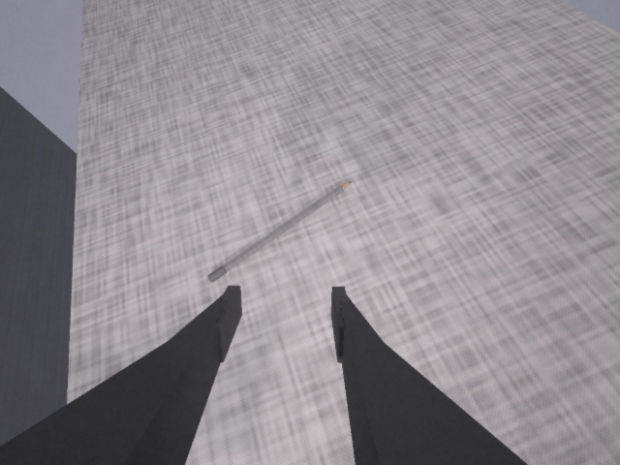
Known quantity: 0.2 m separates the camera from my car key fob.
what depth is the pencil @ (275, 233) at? 0.253 m
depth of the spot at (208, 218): 0.277 m
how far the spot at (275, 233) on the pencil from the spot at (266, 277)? 0.037 m
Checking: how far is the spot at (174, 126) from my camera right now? 0.346 m
